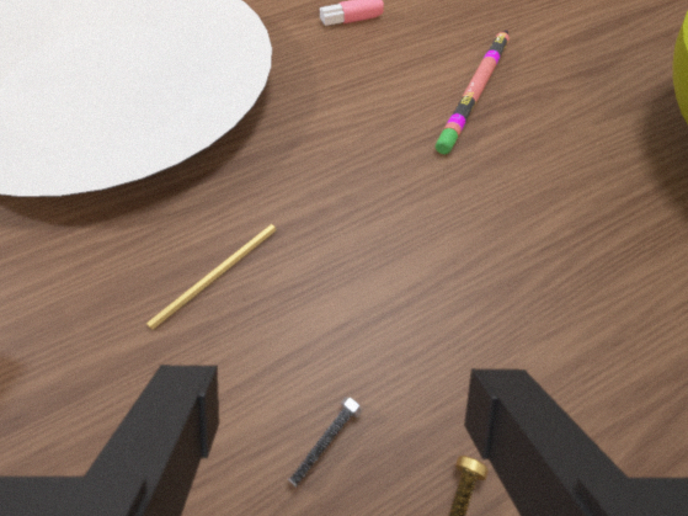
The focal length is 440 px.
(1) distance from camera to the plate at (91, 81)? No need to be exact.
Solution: 0.28 m
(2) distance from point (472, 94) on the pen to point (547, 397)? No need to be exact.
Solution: 0.23 m
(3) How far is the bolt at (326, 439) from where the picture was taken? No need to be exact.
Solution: 0.17 m
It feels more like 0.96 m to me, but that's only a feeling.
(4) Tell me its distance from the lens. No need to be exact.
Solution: 0.17 m
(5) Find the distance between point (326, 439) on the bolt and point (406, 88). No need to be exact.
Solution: 0.23 m
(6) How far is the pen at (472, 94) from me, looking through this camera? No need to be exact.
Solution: 0.28 m
